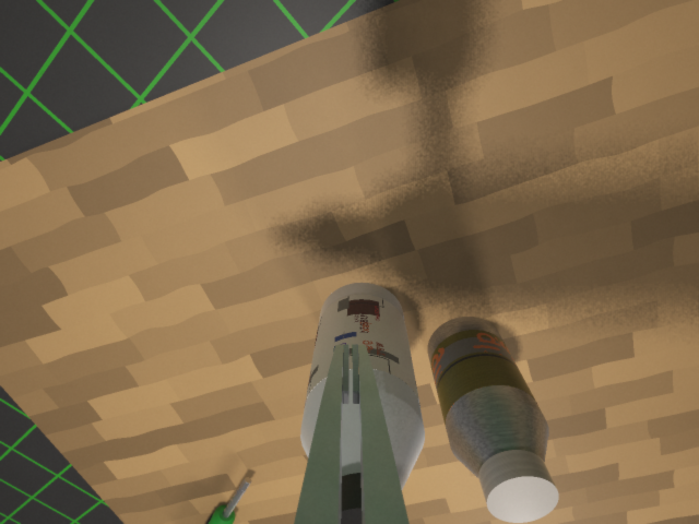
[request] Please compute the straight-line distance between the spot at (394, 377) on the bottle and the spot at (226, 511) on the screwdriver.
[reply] 244 mm
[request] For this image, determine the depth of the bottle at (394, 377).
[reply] 178 mm
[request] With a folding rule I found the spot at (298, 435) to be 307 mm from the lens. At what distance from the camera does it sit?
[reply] 307 mm
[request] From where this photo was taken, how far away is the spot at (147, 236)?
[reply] 241 mm
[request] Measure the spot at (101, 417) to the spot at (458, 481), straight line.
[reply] 281 mm
